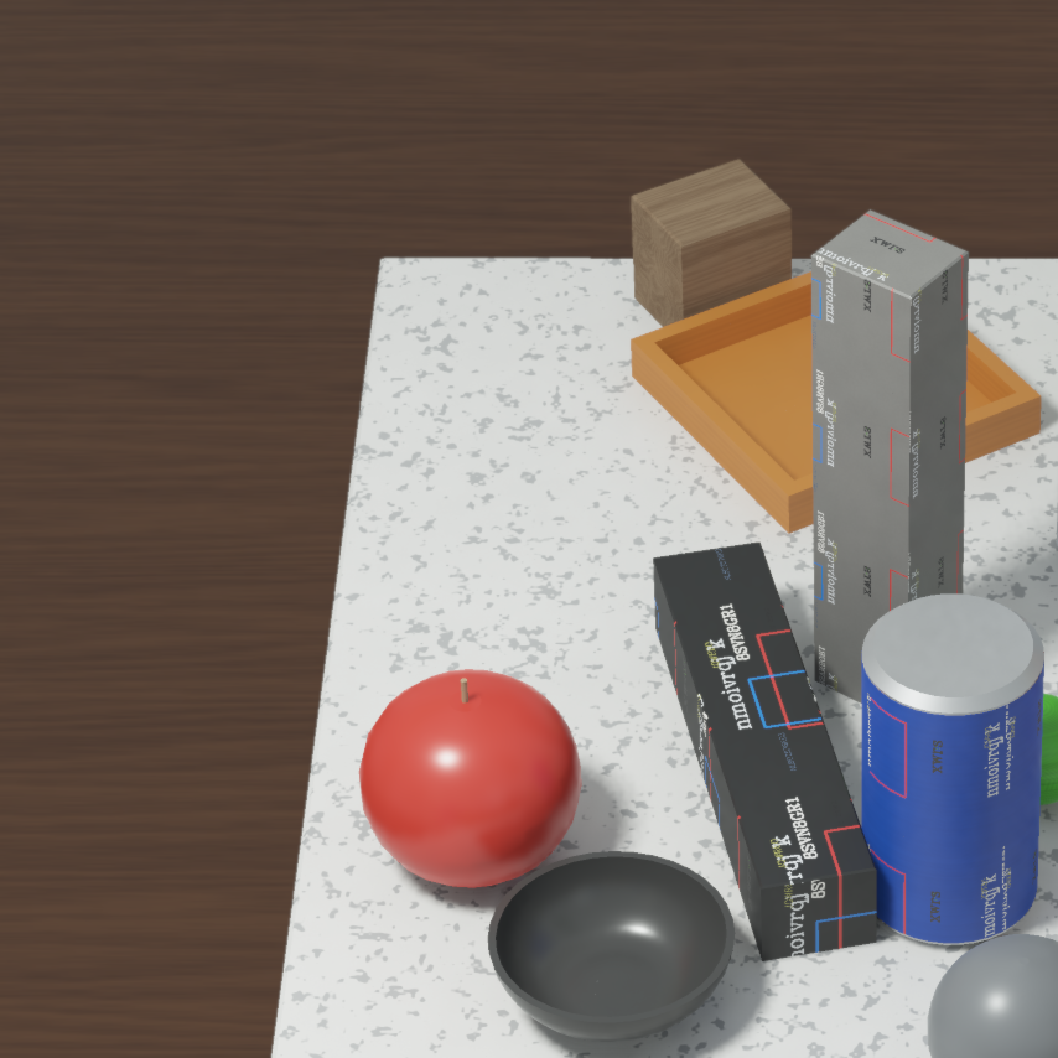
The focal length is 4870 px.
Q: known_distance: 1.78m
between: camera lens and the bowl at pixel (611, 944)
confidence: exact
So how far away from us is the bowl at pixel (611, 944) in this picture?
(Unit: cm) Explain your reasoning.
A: Distance from the camera ≈ 178.0 cm (given)
No estimate is needed, so the answer is 178.0 cm.
